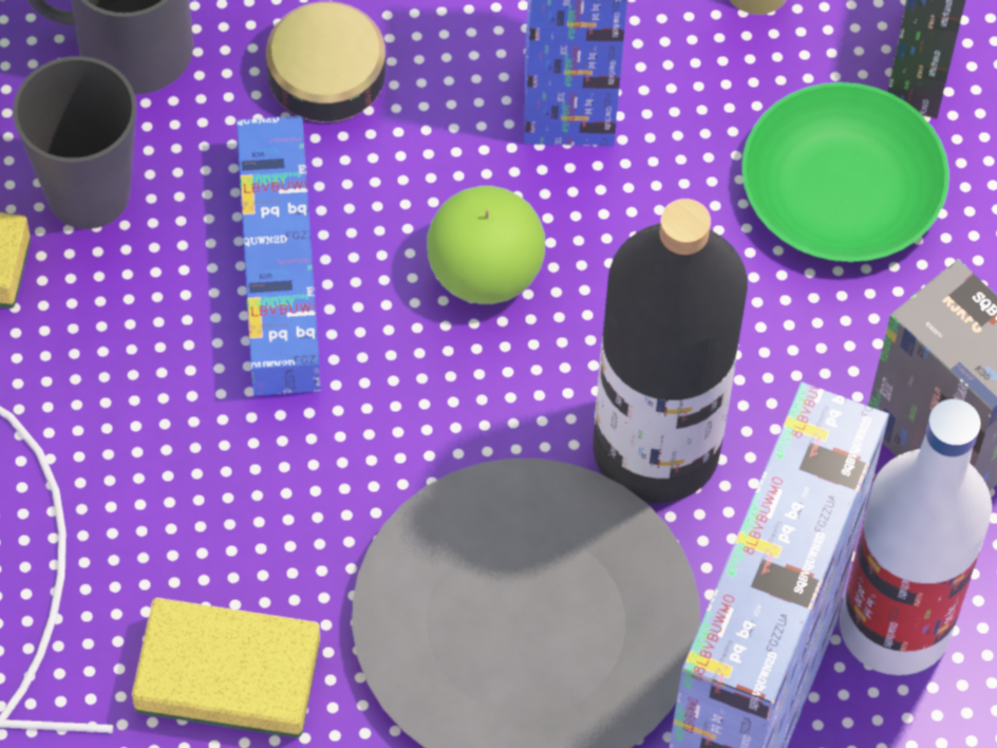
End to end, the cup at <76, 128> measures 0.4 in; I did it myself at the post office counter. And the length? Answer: That 0.4 in doesn't fit this picture. I'd estimate 0.4 feet.
